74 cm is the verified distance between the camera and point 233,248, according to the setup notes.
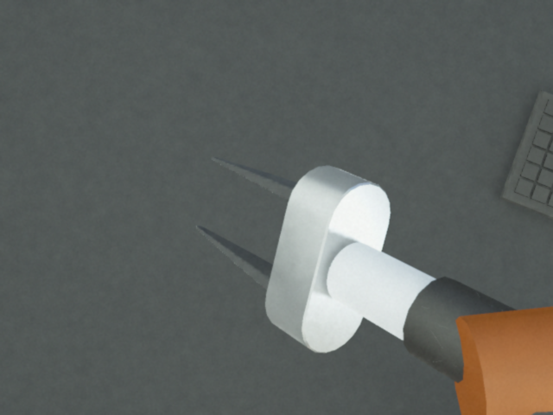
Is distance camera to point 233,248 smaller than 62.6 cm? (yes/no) No.
